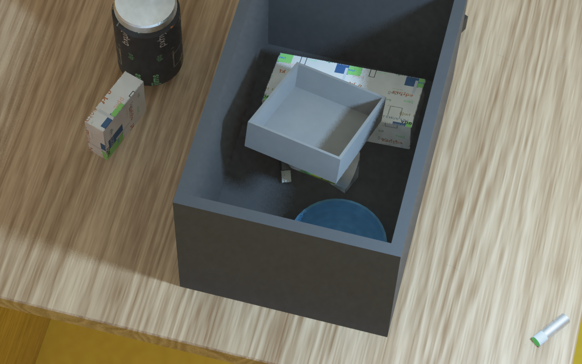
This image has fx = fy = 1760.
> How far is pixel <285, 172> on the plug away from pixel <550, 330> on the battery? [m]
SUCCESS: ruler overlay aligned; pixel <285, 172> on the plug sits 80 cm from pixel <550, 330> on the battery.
0.8m
